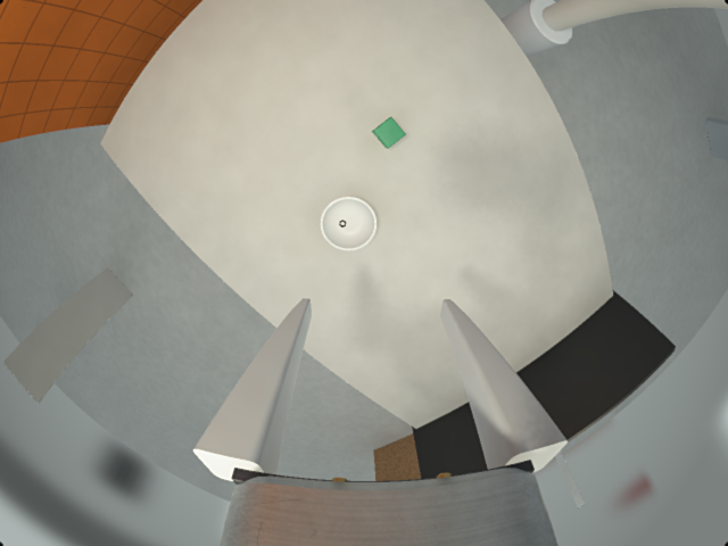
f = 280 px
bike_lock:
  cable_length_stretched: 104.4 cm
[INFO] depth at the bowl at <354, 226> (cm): 41.3
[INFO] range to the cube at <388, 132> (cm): 32.8
